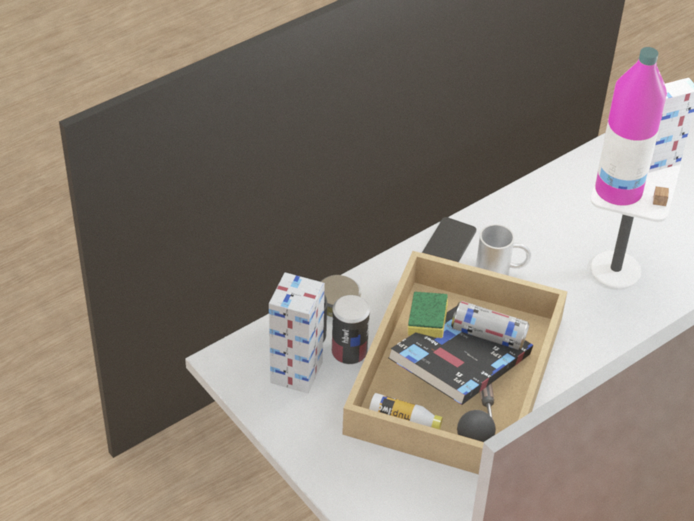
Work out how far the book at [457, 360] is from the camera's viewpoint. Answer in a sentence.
The z-distance from the camera to the book at [457, 360] is 258 cm.
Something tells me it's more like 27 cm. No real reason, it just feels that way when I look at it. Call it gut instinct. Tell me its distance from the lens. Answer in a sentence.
The z-distance from the camera to the book at [457, 360] is 258 cm.
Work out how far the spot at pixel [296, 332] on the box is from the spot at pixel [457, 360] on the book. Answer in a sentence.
Going straight from the spot at pixel [296, 332] on the box to the spot at pixel [457, 360] on the book covers 30 cm.
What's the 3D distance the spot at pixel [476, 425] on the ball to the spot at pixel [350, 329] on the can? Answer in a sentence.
In the real scene, the spot at pixel [476, 425] on the ball and the spot at pixel [350, 329] on the can are separated by 28 cm, point to point.
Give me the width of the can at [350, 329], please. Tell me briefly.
In reality, the can at [350, 329] is 6 cm wide.
